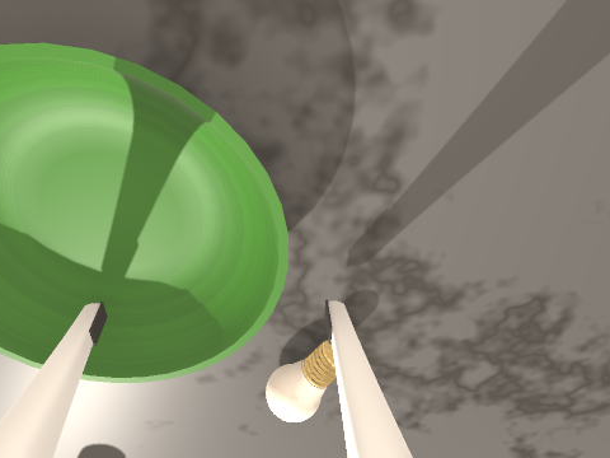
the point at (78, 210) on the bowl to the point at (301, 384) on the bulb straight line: 10.7 centimeters.
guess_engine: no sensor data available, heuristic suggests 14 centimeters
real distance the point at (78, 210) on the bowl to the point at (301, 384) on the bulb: 10.7 centimeters.
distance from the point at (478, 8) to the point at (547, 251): 9.2 centimeters.
